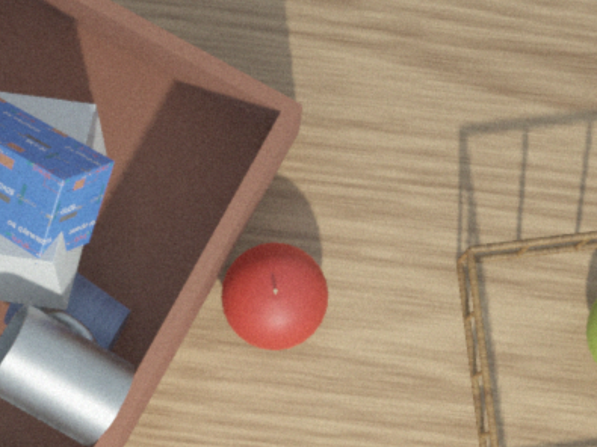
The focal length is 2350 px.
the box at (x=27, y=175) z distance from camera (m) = 1.7
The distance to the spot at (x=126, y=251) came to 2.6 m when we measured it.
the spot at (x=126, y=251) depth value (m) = 2.6
